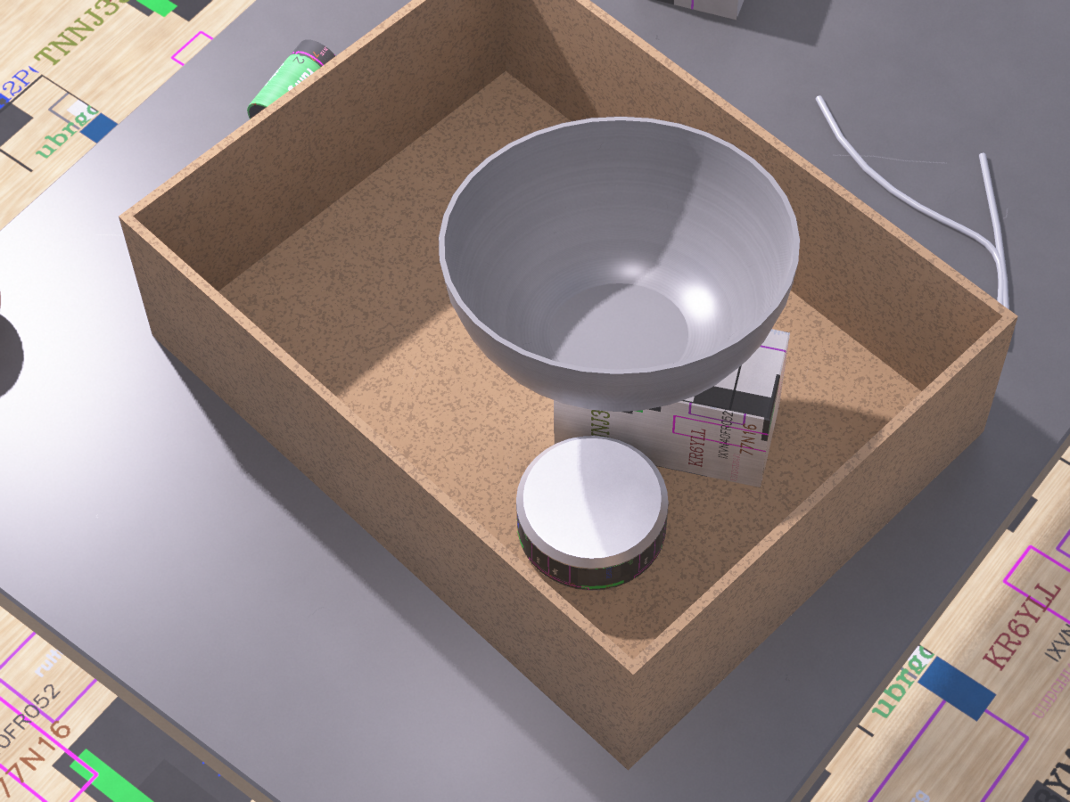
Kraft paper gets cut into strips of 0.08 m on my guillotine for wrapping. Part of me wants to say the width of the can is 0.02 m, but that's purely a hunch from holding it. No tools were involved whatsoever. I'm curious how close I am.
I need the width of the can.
About 0.08 m.
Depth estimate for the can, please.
About 1.25 m.
